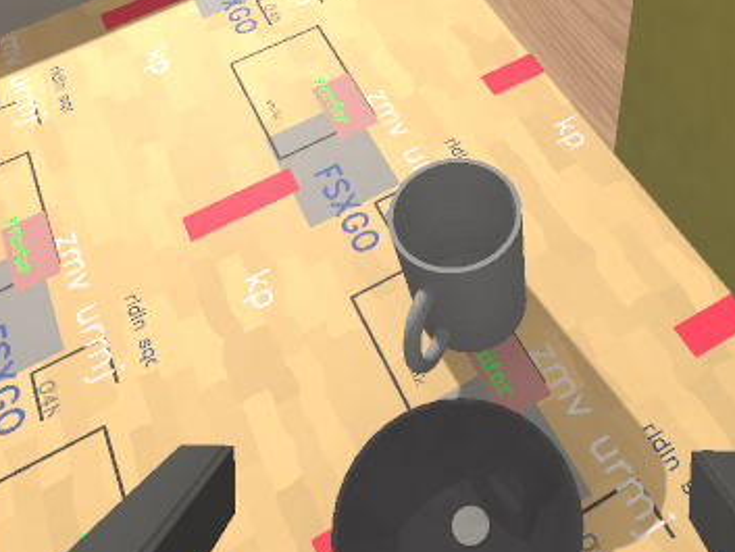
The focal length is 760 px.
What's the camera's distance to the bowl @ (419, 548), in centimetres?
roughly 44.2 cm
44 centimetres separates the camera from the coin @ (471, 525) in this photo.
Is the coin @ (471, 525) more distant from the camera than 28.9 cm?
yes
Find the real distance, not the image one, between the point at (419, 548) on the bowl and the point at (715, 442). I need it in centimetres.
roughly 18.1 cm
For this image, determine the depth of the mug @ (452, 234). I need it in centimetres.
roughly 49.8 cm
